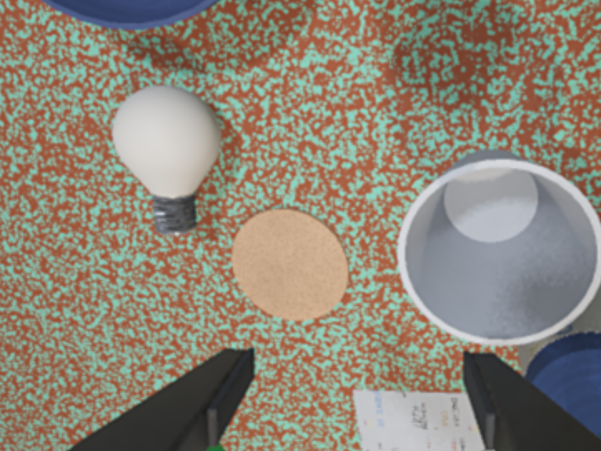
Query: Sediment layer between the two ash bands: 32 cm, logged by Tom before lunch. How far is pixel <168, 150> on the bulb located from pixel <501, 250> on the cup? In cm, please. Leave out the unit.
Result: 19.9
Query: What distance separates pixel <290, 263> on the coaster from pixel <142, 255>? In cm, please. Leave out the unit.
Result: 11.8
